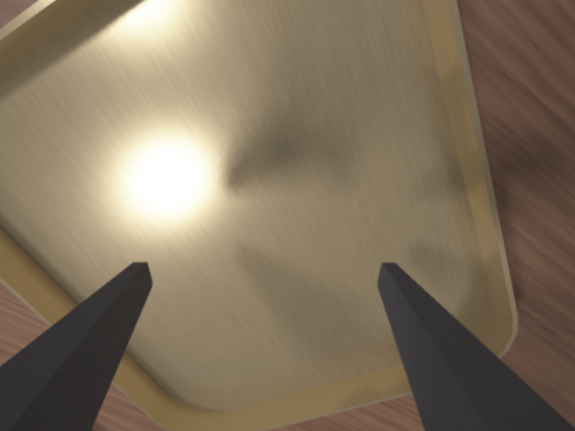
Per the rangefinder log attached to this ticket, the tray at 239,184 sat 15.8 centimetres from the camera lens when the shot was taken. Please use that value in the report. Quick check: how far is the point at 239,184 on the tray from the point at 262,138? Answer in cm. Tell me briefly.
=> 2.7 cm
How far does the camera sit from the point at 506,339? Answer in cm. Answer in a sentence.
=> The depth is 18 cm.
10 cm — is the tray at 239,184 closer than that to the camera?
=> Nope.
